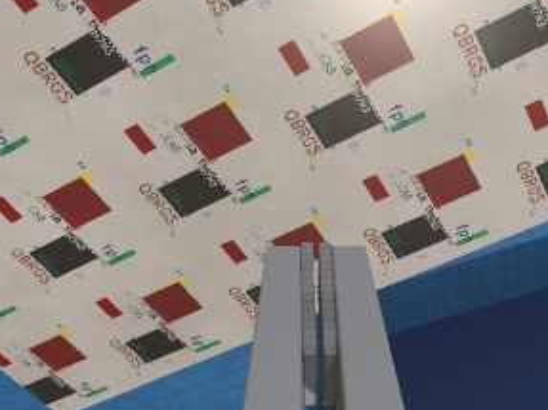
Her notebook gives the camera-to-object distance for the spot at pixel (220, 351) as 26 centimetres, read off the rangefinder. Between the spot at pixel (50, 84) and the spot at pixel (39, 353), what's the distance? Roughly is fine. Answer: I get 11 centimetres.
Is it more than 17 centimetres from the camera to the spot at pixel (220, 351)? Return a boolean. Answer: True
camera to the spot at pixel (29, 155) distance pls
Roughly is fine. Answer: Depth: 20 centimetres.
